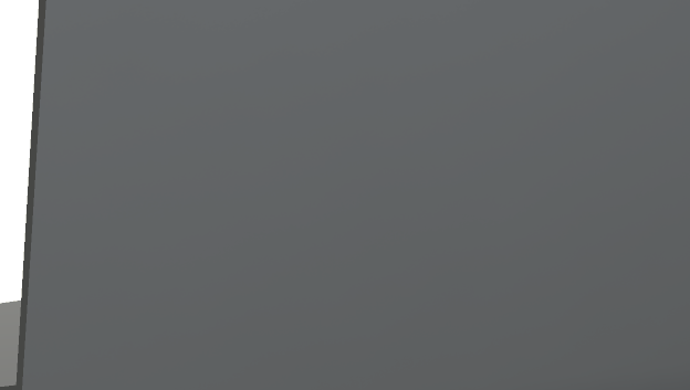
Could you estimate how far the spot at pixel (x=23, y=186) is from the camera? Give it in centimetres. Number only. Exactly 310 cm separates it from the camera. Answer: 310
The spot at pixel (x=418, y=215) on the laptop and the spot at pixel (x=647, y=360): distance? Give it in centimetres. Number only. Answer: 13.1
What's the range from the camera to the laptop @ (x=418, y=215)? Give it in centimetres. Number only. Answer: 58.6
